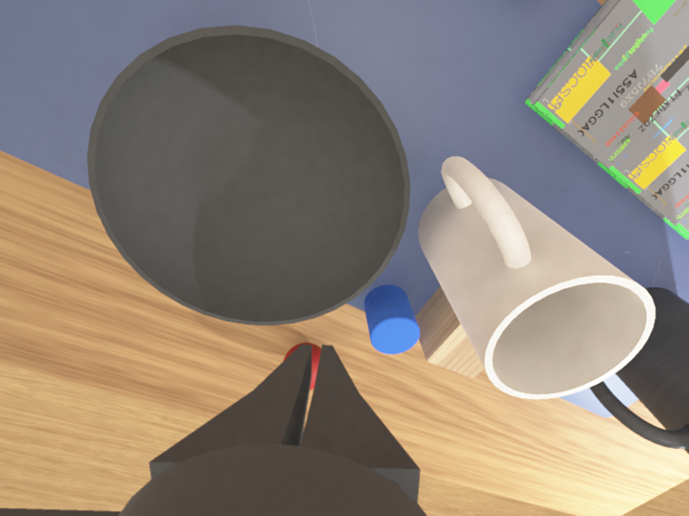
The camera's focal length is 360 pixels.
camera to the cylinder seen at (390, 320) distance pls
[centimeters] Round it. The cylinder seen at (390, 320) sits about 22 centimeters away.
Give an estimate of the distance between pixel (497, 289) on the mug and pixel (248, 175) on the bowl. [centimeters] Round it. They're about 14 centimeters apart.
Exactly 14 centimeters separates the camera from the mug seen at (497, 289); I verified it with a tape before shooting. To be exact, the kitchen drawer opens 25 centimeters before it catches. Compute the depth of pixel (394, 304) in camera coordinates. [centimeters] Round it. 23 centimeters.
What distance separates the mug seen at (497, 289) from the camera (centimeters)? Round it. The depth is 14 centimeters.
